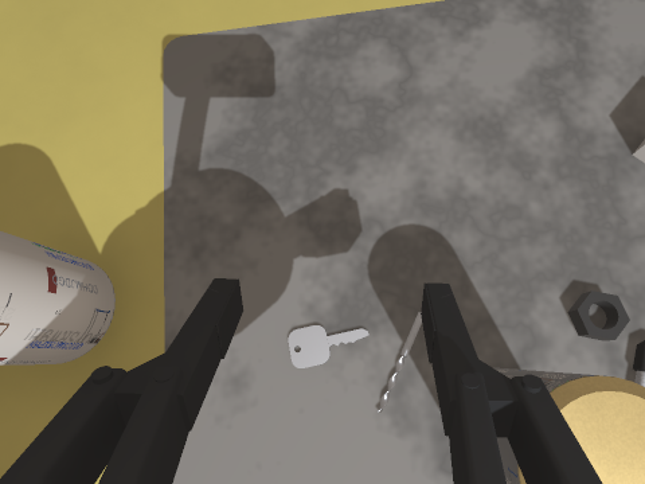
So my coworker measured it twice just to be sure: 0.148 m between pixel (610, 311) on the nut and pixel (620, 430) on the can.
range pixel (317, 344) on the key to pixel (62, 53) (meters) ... 0.288
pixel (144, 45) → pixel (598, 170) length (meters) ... 0.332
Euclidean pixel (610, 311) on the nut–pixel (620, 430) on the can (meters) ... 0.148
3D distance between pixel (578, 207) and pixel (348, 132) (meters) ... 0.157
